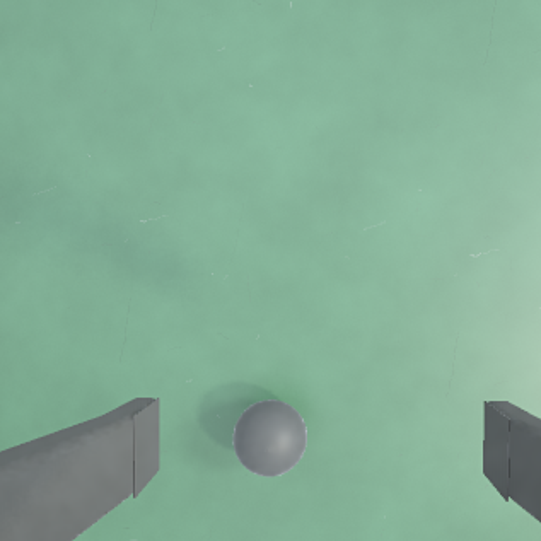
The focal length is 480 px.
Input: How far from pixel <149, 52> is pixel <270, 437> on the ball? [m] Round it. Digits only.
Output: 0.24
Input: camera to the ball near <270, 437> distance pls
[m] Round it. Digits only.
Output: 0.26
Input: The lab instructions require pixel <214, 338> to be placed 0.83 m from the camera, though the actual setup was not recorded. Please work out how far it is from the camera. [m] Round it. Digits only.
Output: 0.3
